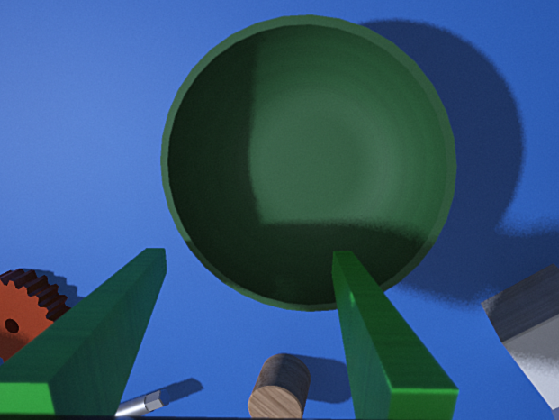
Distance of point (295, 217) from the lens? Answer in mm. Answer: 184
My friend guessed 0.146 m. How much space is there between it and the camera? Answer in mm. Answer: 184
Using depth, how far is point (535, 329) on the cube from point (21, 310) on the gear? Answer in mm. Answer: 236
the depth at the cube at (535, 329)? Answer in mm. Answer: 146
